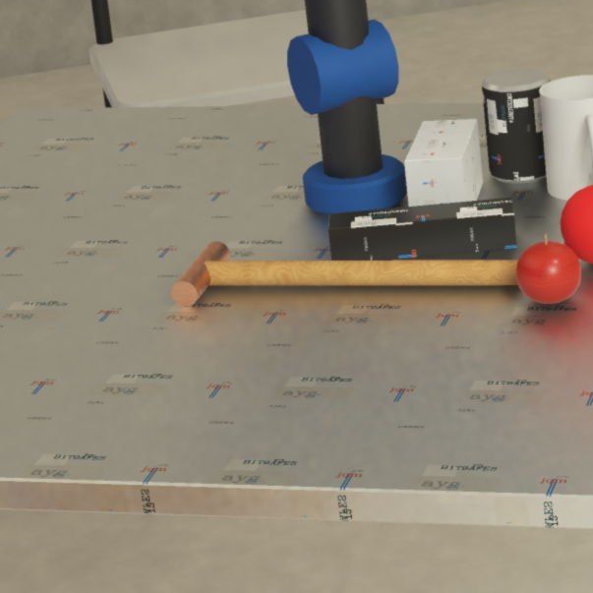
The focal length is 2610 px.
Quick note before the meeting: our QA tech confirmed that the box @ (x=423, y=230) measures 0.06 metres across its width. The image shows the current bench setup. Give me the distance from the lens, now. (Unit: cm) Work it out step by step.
True size = 6.0 cm (your figure)
Edge pixels: (419, 205), (424, 256)
Size in pixels = √((424 − 419)² + (256 − 205)²) = 51 px
Depth = focal length × true size ÷ size in pixels = 2610 × 6.0 ÷ 51 = 307.1 cm
